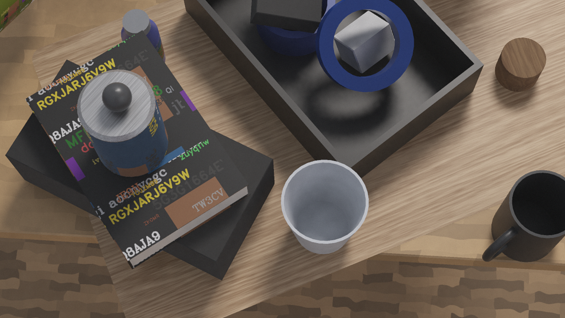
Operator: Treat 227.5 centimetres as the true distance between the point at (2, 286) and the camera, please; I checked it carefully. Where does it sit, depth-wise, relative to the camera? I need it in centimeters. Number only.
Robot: 227.5
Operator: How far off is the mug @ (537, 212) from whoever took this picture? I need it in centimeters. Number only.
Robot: 148.8
